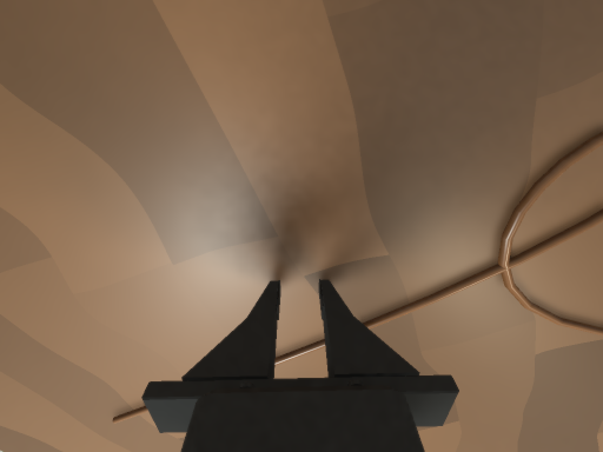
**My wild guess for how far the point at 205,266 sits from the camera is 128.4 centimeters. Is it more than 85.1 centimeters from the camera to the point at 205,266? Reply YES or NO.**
NO

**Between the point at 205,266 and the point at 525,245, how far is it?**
around 16.6 centimeters

